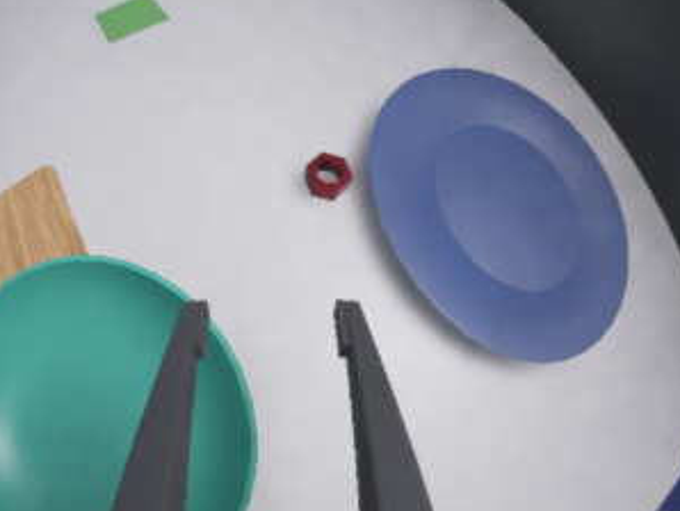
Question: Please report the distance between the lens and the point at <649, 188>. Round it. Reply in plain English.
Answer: I'd say 33 centimetres.

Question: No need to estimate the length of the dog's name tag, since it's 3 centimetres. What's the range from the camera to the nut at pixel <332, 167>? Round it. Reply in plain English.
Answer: The nut at pixel <332, 167> sits about 25 centimetres away.

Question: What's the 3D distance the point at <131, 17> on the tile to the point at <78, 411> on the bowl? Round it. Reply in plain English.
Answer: Approximately 32 centimetres.

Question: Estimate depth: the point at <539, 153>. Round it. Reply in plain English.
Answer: Approximately 30 centimetres.

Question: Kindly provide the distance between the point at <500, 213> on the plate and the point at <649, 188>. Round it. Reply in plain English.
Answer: That's roughly 24 centimetres.

